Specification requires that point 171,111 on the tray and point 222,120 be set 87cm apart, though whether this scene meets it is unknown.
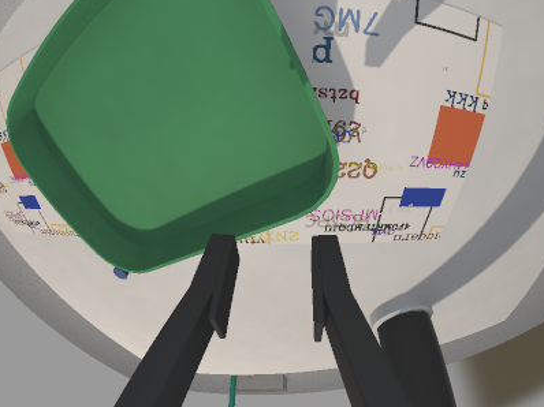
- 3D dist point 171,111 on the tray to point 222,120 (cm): 3.7
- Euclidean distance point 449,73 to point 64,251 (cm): 45.5
